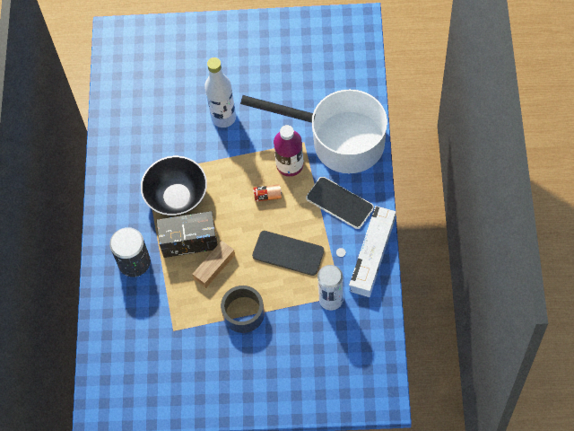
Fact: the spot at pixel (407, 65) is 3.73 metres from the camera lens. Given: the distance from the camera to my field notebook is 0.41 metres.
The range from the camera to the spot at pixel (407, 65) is 3.73 metres.
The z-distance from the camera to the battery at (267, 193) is 2.81 metres.
